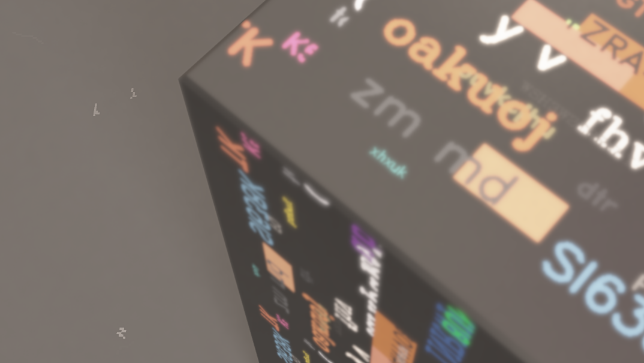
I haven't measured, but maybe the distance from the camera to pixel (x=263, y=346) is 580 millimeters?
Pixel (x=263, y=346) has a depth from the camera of 230 millimeters.
